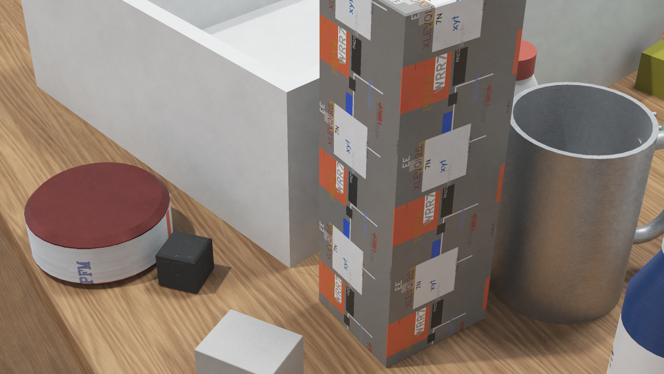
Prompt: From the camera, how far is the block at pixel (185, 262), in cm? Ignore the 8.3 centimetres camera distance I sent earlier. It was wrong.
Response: 55.7

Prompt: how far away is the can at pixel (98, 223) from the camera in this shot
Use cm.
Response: 56.7

